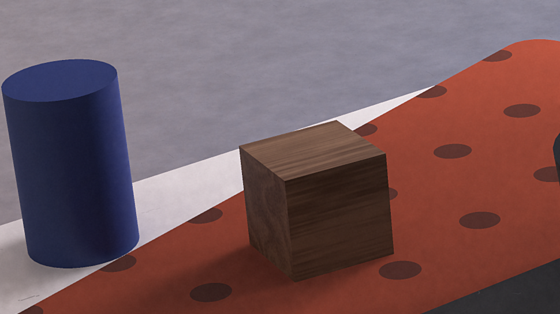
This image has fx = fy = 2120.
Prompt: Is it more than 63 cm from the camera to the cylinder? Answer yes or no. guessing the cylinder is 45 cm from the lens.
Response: Yes

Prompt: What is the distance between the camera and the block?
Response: It's 79.3 cm away.

